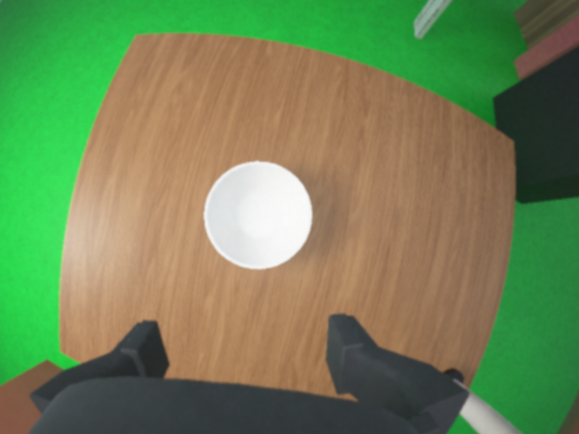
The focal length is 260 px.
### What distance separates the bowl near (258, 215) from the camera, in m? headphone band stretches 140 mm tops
about 0.417 meters

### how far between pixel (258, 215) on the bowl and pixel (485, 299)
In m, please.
about 0.539 meters

